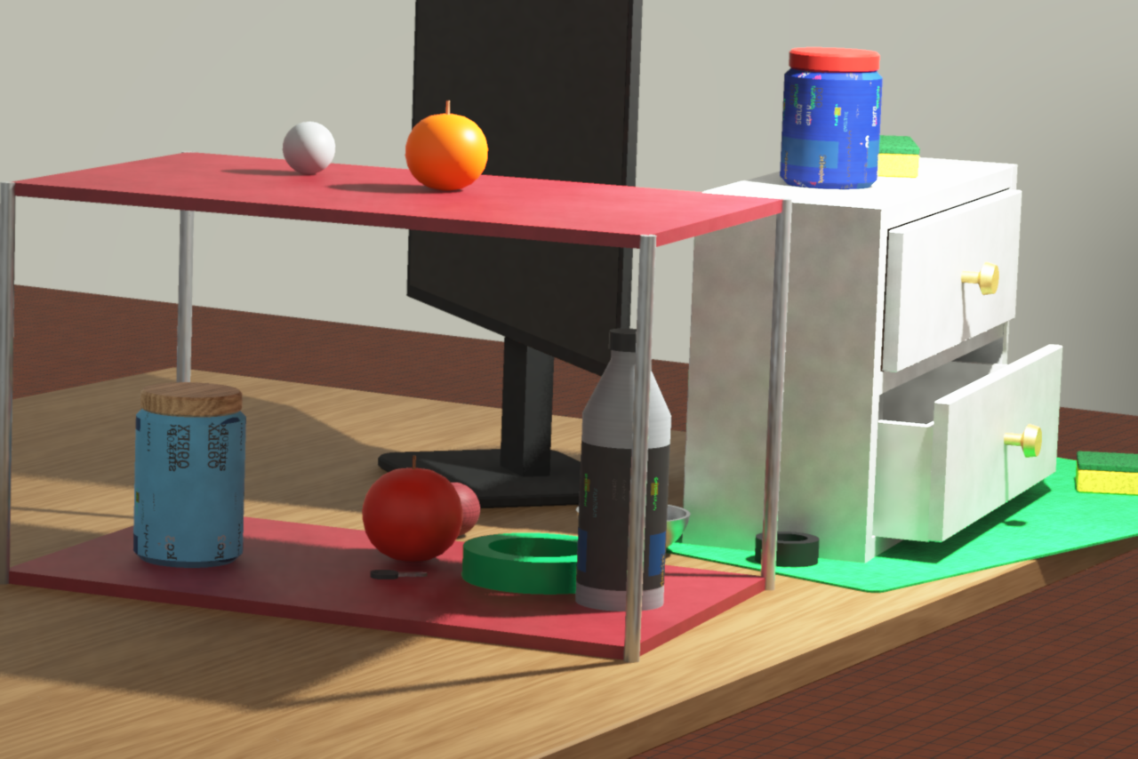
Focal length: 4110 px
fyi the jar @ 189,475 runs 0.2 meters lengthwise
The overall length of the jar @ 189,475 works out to 0.2 meters.
